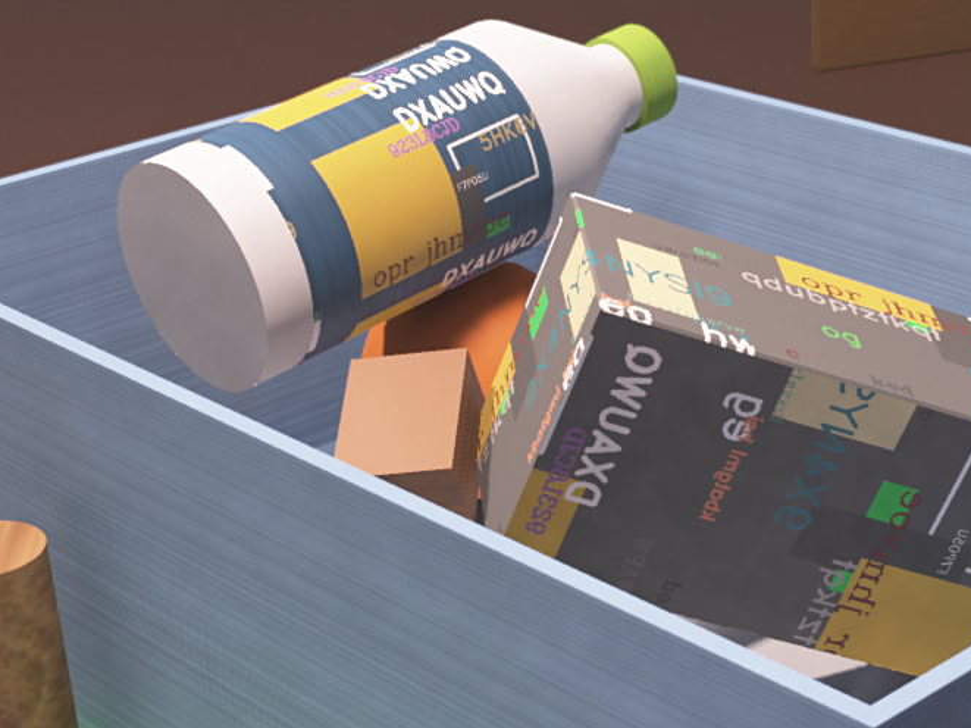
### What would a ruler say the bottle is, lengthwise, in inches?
6.9in.

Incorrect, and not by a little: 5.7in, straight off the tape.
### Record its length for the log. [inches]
5.7in.

